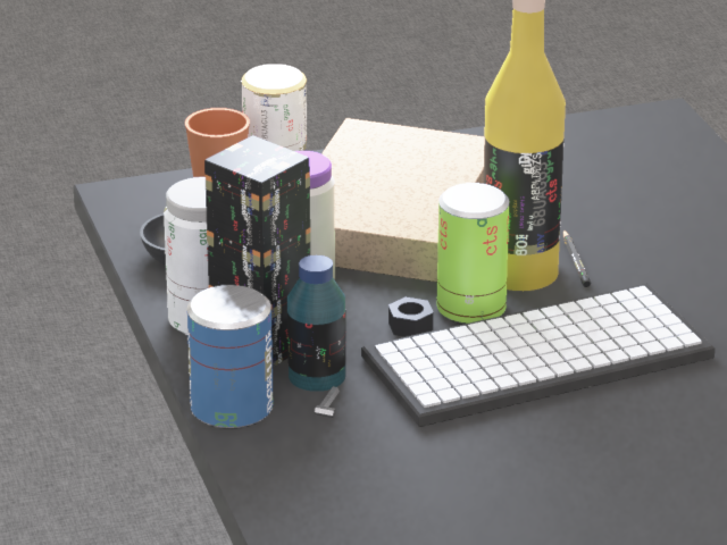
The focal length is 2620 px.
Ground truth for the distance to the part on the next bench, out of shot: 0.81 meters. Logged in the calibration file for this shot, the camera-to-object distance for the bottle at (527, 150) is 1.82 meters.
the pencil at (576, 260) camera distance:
1.9 meters
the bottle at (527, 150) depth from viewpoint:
1.82 meters
